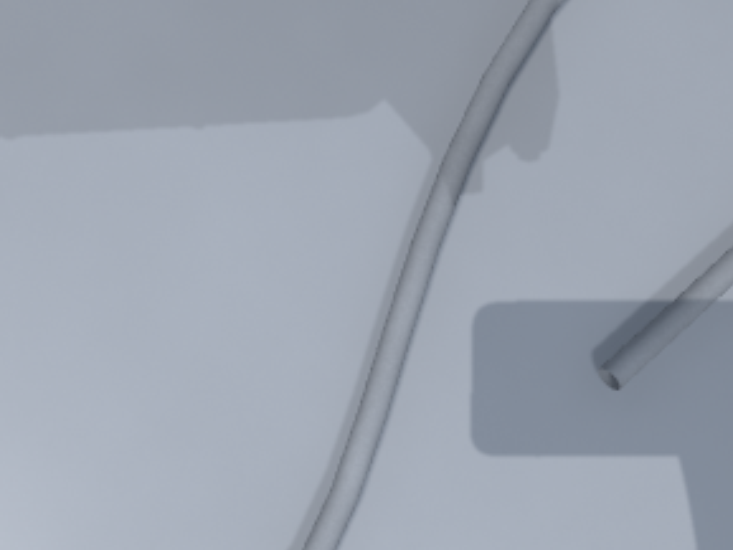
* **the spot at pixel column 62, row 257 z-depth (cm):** 20.6
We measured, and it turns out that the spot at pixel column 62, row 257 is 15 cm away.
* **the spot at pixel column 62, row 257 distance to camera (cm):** 15
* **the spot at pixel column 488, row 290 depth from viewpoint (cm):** 16.2
